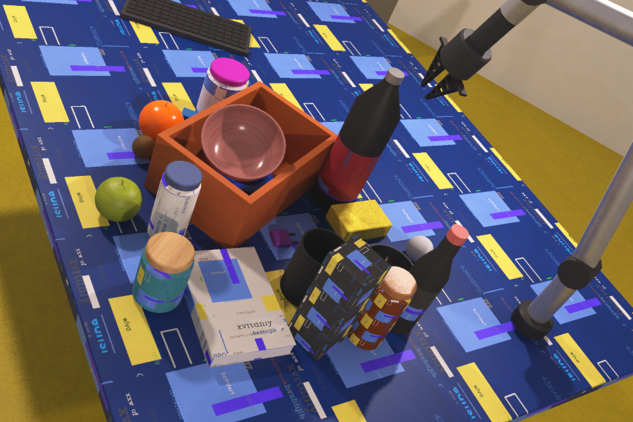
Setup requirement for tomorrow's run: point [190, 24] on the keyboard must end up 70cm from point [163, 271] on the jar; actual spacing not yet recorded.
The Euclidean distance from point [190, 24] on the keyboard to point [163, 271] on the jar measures 84cm.
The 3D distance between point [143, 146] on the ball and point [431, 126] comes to 77.5cm.
